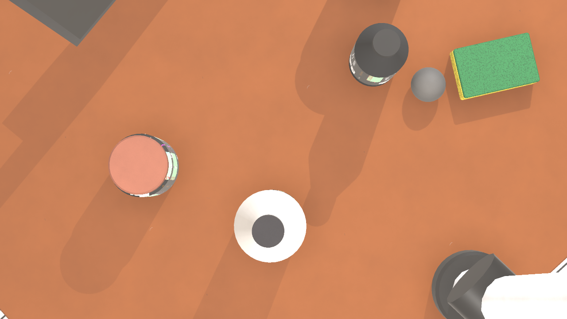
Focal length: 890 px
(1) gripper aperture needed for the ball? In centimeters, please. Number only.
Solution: 4.2
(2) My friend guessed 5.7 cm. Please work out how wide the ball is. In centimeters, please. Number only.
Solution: 4.2
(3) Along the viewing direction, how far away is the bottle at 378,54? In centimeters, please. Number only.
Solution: 97.7
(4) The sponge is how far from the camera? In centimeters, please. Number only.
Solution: 109.6
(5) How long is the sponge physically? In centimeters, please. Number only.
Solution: 9.9
